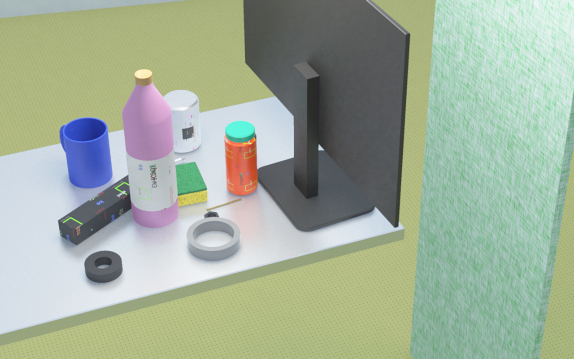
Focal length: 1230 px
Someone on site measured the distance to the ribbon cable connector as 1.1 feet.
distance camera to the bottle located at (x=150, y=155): 7.2 feet.
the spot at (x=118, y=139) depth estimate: 8.3 feet.
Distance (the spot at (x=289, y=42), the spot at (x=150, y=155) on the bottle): 1.1 feet.
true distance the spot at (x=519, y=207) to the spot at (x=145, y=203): 2.6 feet.
